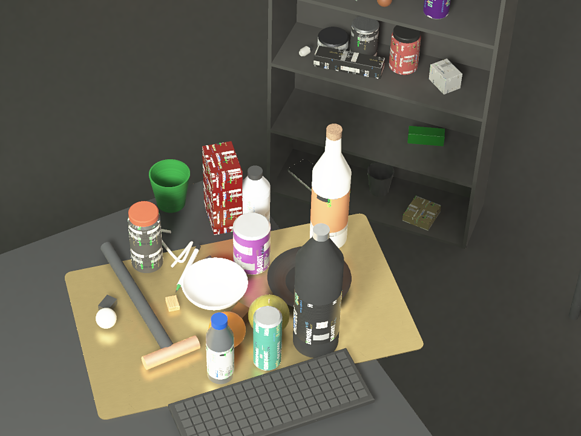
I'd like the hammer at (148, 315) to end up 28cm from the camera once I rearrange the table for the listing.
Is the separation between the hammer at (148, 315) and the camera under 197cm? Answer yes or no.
no

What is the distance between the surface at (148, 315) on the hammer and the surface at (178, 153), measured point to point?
163cm

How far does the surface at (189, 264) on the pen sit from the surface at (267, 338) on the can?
32cm

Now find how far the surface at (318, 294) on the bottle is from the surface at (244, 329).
20cm

